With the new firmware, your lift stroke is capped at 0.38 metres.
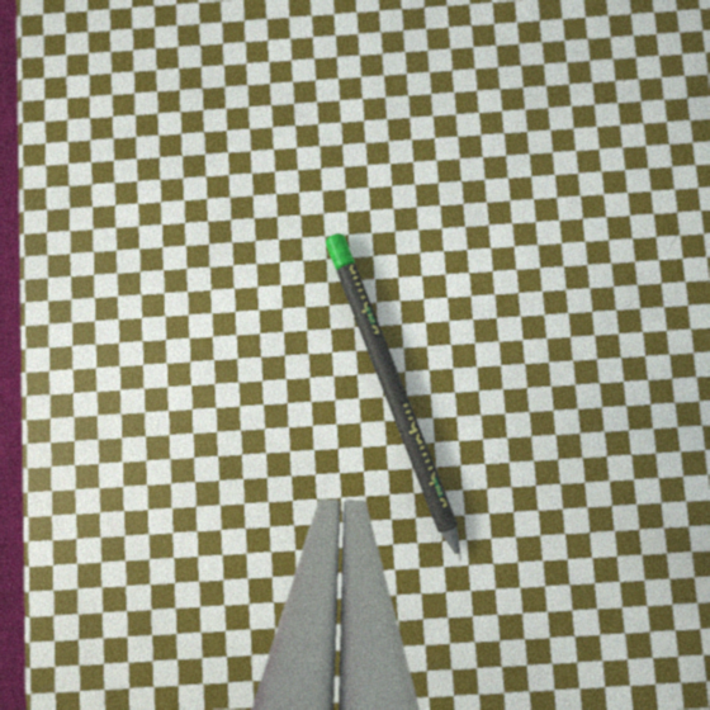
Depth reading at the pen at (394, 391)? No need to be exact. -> 0.18 metres
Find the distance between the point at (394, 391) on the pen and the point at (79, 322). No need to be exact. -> 0.14 metres
